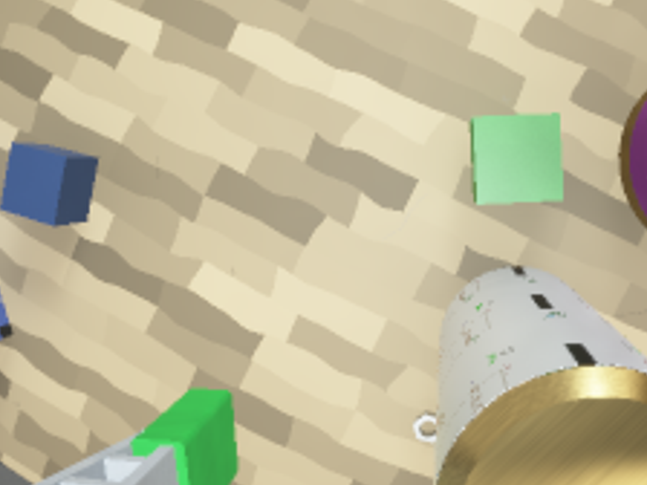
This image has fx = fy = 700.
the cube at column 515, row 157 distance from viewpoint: 204 millimetres
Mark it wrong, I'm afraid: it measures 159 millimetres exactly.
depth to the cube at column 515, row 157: 159 millimetres
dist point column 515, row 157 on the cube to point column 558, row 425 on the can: 90 millimetres
